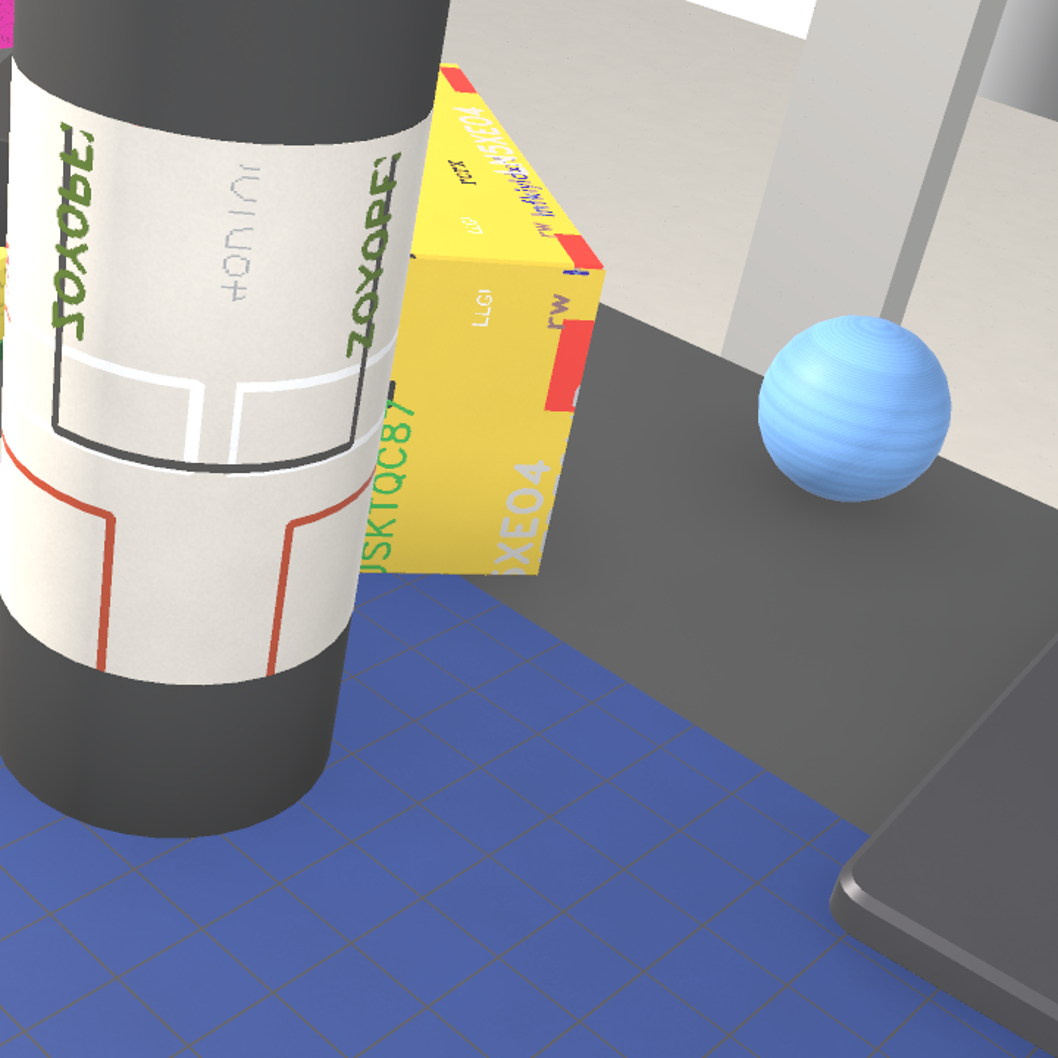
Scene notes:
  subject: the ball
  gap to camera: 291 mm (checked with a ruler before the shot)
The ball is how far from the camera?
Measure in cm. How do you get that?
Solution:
Depth = 29.1 cm, as given
Answer: 29.1 cm
